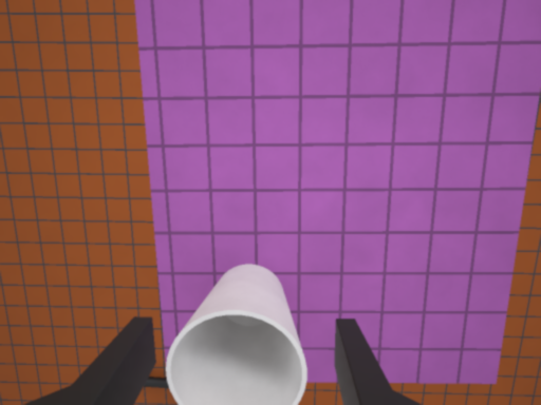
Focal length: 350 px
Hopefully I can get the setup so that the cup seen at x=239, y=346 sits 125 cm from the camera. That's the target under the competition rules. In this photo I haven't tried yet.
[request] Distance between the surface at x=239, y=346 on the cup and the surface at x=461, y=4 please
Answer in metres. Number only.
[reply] 0.333
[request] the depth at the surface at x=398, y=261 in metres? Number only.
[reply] 0.32
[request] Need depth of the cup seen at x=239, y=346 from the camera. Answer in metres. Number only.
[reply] 0.308
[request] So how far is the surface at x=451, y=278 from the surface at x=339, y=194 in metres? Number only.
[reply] 0.132
